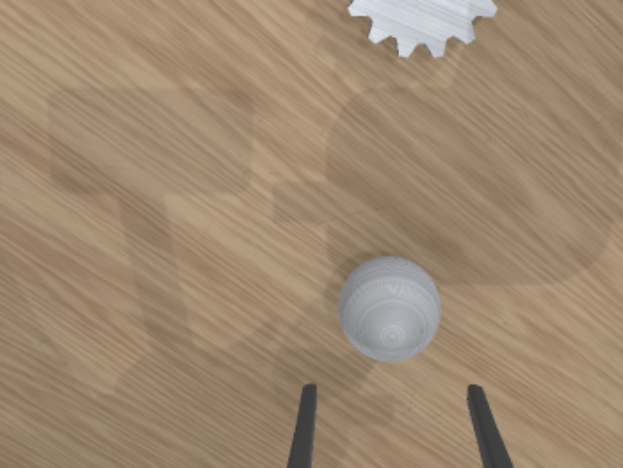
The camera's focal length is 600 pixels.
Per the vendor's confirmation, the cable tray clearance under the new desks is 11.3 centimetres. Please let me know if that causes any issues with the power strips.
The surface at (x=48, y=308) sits 24.1 centimetres from the camera.
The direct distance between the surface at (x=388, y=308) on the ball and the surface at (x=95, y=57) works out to 12.9 centimetres.
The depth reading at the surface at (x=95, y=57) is 20.1 centimetres.
